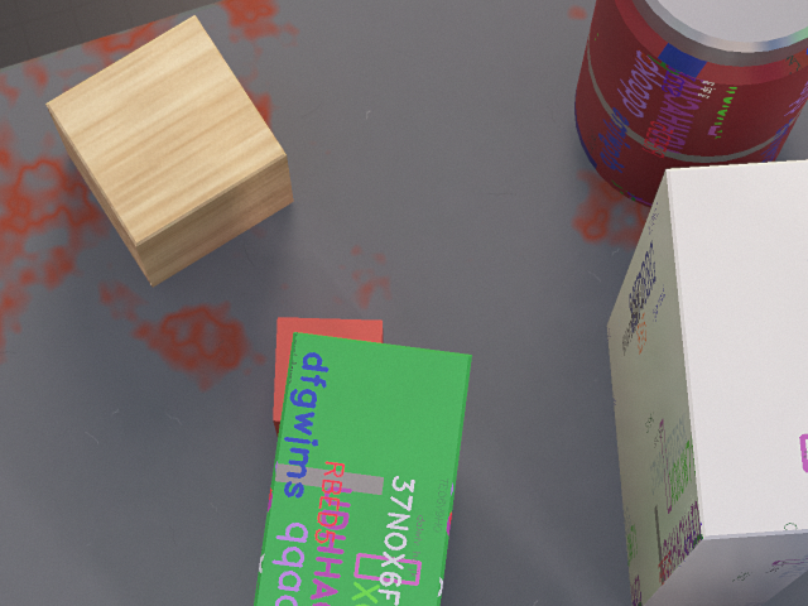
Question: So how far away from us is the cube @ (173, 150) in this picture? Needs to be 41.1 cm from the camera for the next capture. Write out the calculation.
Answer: Physical span ≈ 5.5 cm
Edge pixels: (96, 197), (251, 102)
Span in the image = √((251 − 96)² + (197 − 102)²) = 182 px
Focal length ≈ 2460 px
Distance = focal length × physical span / span in the image = 2460 × 5.5 / 182 = 74.3 cm
